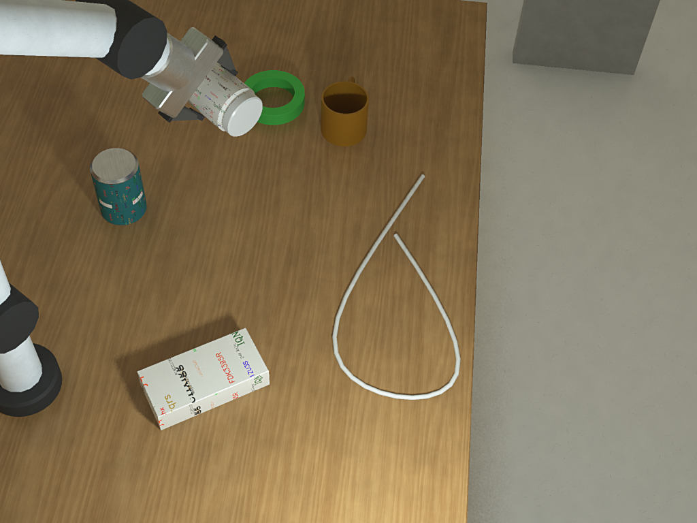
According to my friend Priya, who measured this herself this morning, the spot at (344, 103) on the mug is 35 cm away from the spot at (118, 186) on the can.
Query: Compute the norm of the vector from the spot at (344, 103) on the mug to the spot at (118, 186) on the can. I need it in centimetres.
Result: It comes to 35 cm.
